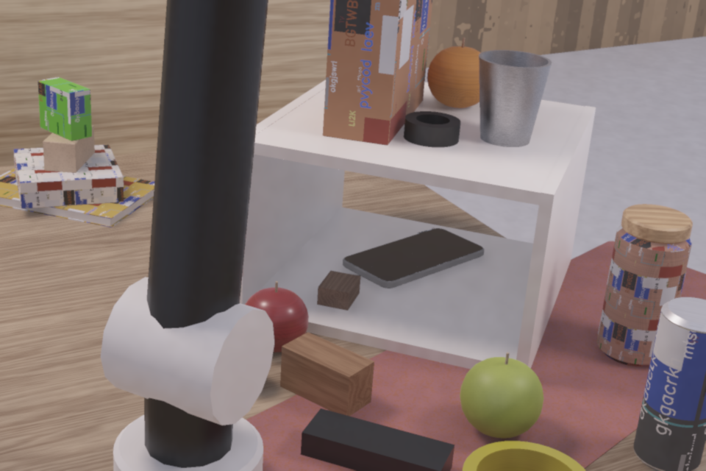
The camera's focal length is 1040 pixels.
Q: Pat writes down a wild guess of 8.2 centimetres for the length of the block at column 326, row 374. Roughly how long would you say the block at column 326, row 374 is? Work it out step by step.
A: Depth ≈ 88.4 cm
Edge pixels: (282, 355), (370, 394)
Span in pixels = √((370 − 282)² + (394 − 355)²) = 96 px
Actual span = depth × span in pixels ÷ focal length = 88.4 × 96 ÷ 1040 = 8.2 cm
